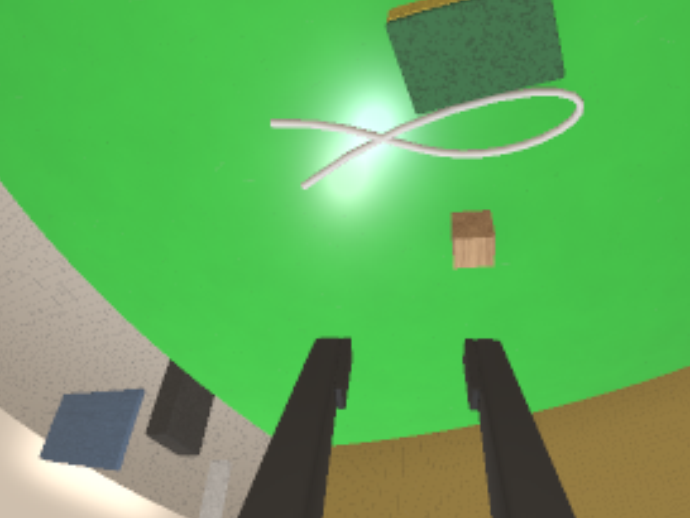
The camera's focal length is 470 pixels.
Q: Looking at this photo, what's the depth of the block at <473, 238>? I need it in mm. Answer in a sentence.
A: Its depth is about 355 mm.
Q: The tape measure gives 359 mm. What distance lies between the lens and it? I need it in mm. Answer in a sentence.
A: The answer is 359 mm.
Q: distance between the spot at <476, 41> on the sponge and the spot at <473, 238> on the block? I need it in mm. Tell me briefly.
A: Straight line: 161 mm.
